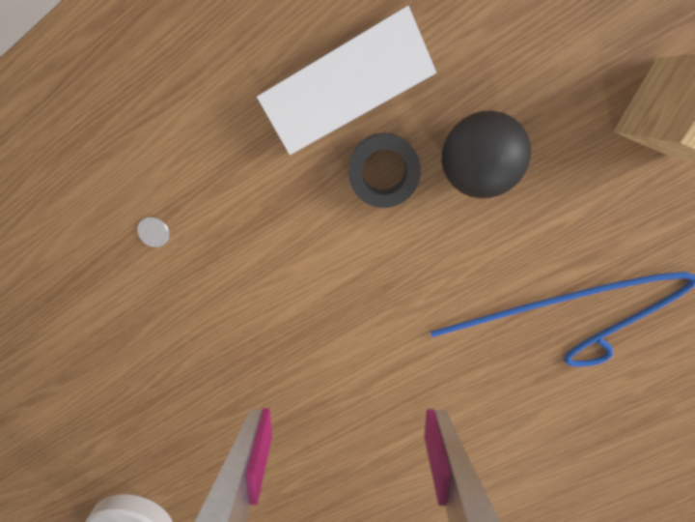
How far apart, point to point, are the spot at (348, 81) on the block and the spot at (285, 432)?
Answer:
32.1 centimetres
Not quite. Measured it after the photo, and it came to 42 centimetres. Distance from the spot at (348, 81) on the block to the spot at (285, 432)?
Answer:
42 centimetres
